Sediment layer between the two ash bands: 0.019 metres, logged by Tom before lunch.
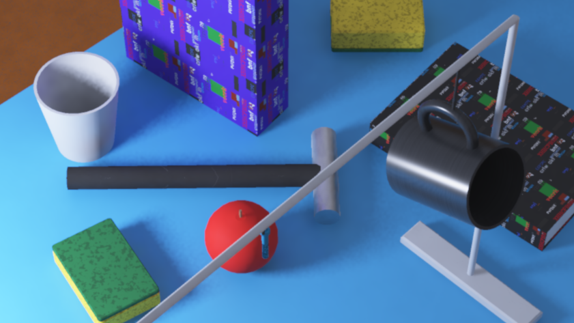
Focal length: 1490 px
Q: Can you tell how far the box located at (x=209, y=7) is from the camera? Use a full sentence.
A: The camera is separated from the box located at (x=209, y=7) by 1.51 metres.
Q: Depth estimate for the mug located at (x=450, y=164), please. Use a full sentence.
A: The camera sees the mug located at (x=450, y=164) at a depth of 1.23 metres.
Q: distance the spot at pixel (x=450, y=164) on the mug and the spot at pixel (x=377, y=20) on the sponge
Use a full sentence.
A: Going straight from the spot at pixel (x=450, y=164) on the mug to the spot at pixel (x=377, y=20) on the sponge covers 0.48 metres.
